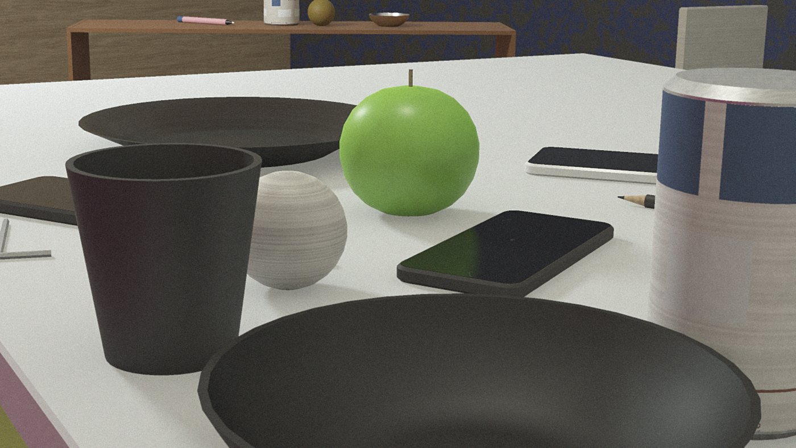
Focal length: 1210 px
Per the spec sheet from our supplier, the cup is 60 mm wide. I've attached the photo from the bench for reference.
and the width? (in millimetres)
60 millimeters
